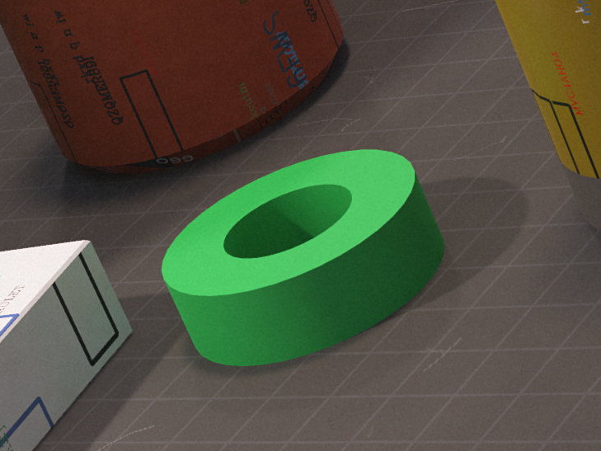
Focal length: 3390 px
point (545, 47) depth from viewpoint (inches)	28.8
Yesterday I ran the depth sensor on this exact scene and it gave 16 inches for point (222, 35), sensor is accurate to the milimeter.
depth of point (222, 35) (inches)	16
